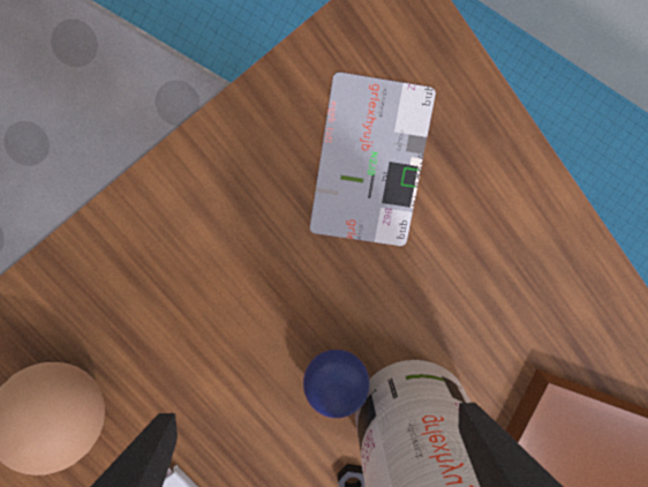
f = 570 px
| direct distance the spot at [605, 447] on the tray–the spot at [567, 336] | 77 millimeters |
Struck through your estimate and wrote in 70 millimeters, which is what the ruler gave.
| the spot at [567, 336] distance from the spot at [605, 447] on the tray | 70 millimeters |
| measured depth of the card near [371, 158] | 276 millimeters |
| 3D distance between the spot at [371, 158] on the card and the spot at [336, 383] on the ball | 109 millimeters |
